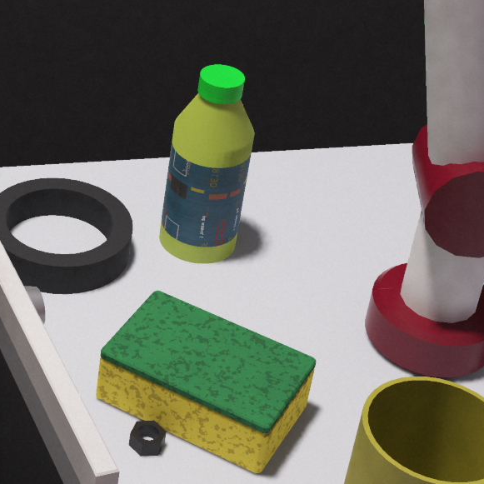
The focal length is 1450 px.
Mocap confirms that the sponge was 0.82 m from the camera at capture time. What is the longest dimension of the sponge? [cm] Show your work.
Depth ≈ 82.0 cm, as given
Edge pixels: (115, 334), (295, 420)
Apparent size = √((295 − 115)² + (420 − 334)²) = 199 px
Actual size = depth × apparent size ÷ focal length = 82.0 × 199 ÷ 1450 = 11.3 cm
